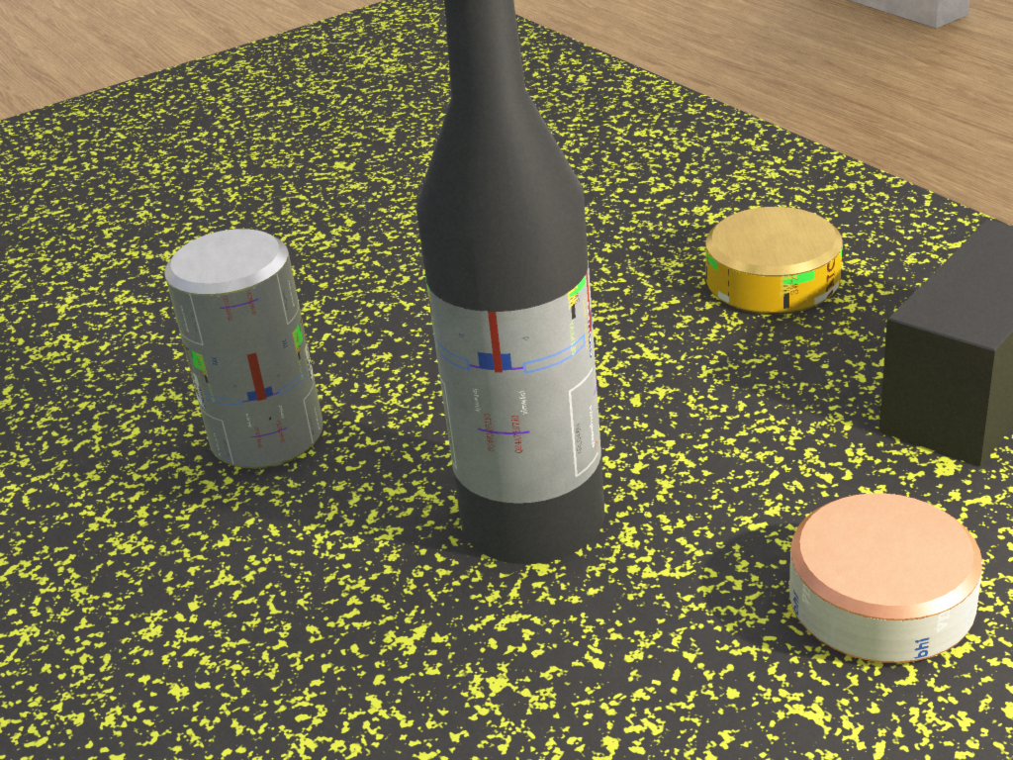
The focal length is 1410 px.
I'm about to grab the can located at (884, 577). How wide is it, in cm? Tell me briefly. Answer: Just about 8.3 centimetres.
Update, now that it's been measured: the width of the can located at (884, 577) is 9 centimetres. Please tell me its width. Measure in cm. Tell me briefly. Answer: 9 centimetres wide.
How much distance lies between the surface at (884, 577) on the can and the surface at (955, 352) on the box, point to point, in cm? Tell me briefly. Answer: 15.7 centimetres
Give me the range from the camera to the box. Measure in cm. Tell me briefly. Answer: 77.5 centimetres from the camera.
